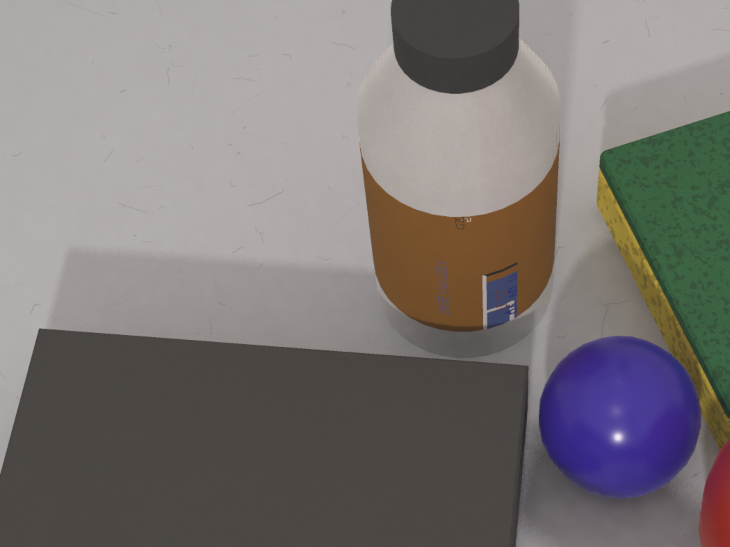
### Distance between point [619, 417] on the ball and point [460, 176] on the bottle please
74 mm.

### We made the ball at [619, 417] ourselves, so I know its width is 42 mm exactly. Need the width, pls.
42 mm.

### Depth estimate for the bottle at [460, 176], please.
423 mm.

